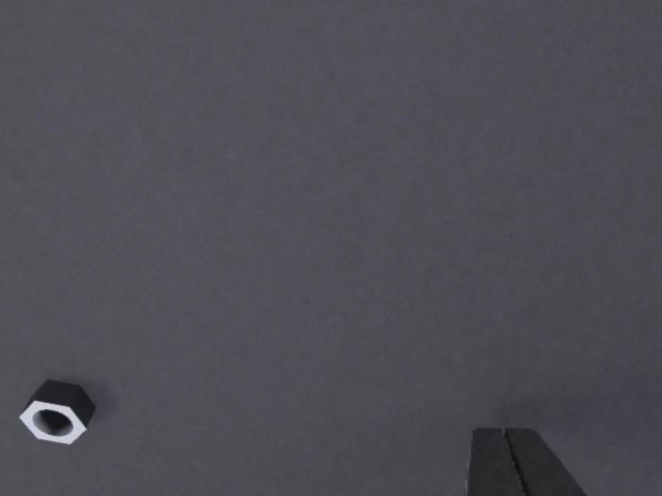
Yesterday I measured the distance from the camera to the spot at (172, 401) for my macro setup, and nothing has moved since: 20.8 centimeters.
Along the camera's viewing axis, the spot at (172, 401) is 20.8 centimeters out.
